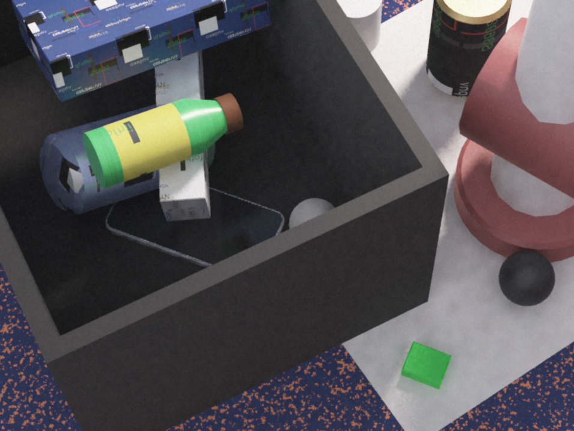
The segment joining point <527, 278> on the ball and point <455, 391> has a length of 10.9 cm.
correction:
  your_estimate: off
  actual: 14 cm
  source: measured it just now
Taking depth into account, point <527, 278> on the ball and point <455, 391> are 14 cm apart.
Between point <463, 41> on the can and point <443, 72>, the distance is 7.4 cm.
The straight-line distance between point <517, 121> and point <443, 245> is 22.3 cm.
